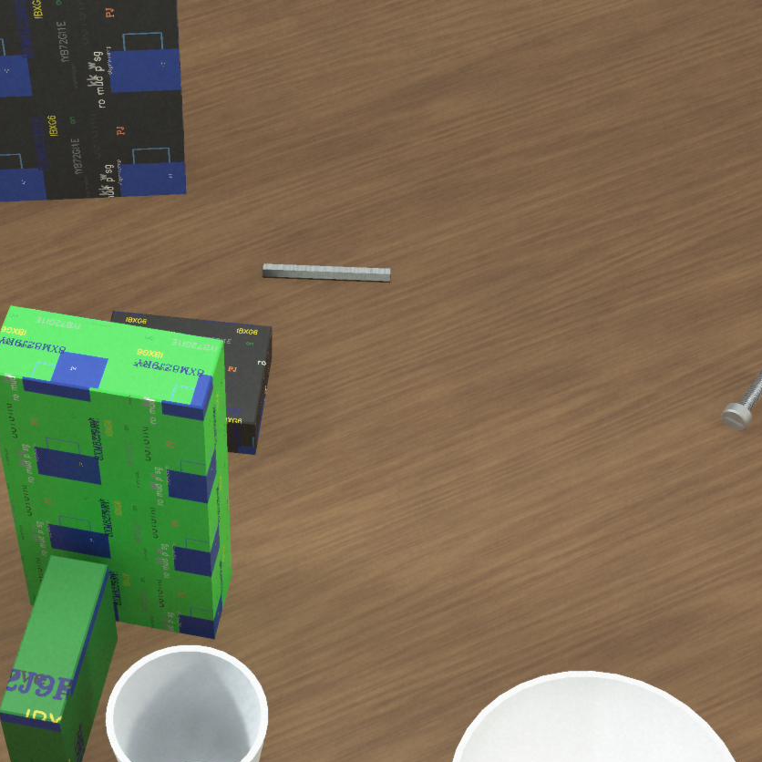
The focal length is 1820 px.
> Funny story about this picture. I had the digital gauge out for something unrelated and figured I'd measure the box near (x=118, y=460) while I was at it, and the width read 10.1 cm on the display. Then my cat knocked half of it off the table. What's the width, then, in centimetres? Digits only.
10.1
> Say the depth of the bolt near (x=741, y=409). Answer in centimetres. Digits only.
97.3
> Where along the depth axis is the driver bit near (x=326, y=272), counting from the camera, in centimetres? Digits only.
104.5
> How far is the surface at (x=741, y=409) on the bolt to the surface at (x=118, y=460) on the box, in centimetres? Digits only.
36.4
